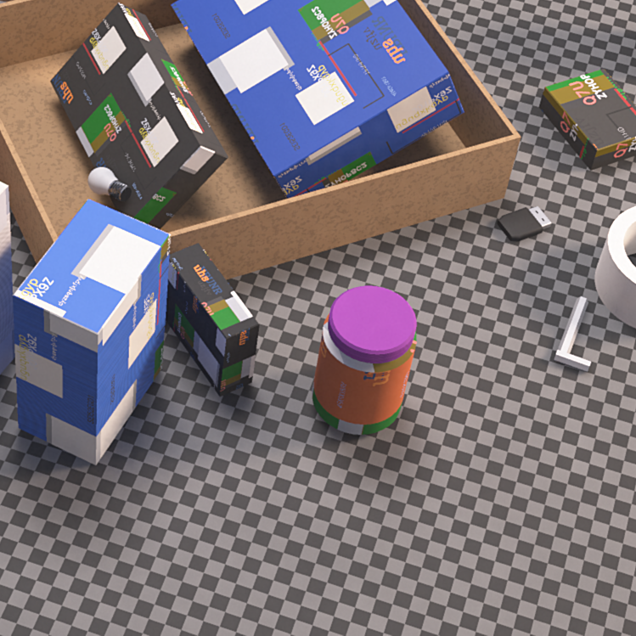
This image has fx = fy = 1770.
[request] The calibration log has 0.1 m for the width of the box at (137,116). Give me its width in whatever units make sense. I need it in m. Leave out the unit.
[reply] 0.1
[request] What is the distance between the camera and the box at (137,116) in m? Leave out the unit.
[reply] 1.41
